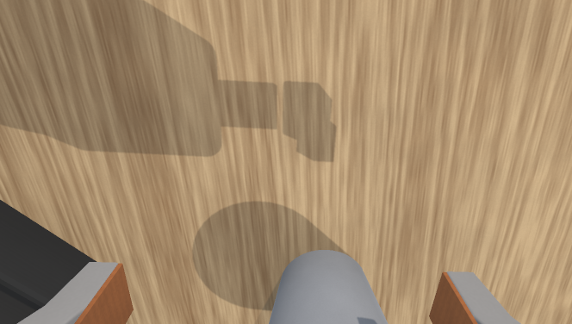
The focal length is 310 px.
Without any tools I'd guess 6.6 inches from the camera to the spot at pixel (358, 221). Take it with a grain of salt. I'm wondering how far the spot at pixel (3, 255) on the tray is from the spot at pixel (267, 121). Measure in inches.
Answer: 6.8
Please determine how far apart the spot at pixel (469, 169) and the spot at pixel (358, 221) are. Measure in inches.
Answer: 3
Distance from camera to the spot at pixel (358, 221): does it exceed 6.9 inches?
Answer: Yes
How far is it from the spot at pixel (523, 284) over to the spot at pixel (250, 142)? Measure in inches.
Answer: 8.7
